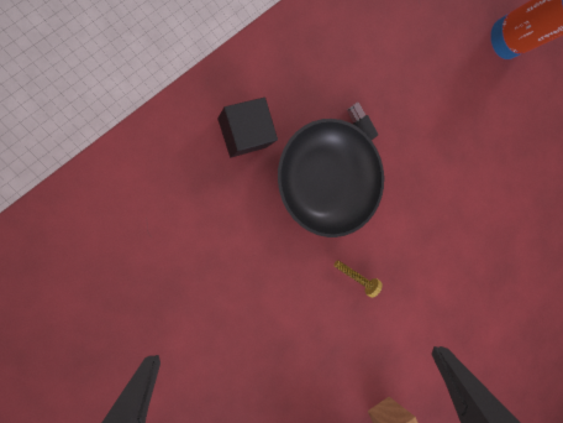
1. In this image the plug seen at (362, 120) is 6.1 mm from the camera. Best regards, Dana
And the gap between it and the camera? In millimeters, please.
That 6.1 mm doesn't fit this picture. I'd estimate 358 mm.
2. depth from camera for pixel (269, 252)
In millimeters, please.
339 mm
